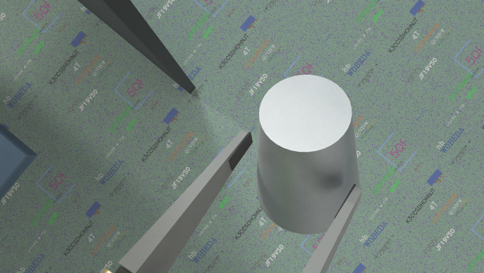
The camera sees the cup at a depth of 28.2 cm.
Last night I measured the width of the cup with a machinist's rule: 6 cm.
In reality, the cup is 6 cm wide.
